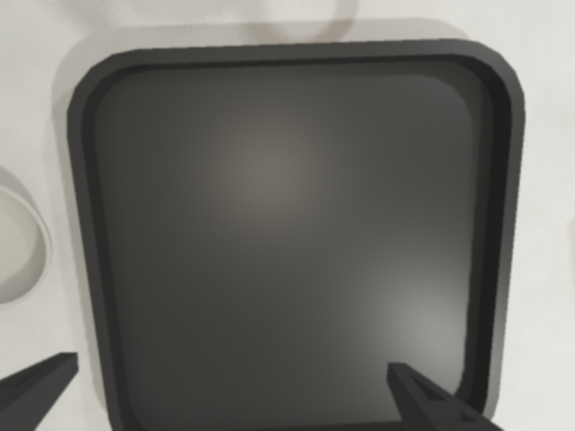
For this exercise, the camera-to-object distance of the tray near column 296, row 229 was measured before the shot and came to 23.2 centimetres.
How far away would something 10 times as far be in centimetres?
232 centimetres
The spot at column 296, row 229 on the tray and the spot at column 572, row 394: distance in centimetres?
24.5 centimetres
